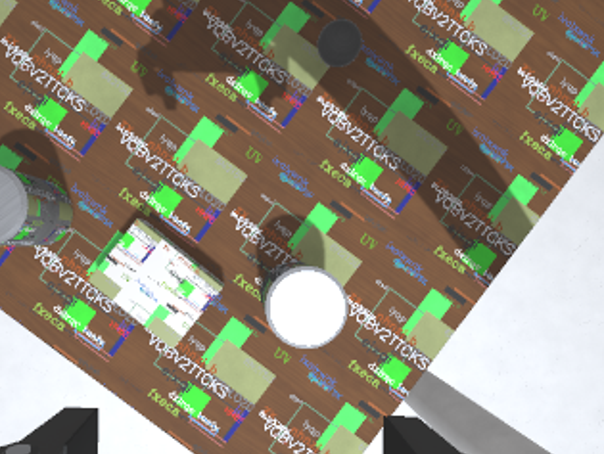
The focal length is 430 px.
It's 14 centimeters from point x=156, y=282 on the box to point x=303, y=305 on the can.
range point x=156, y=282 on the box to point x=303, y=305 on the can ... 14 centimeters
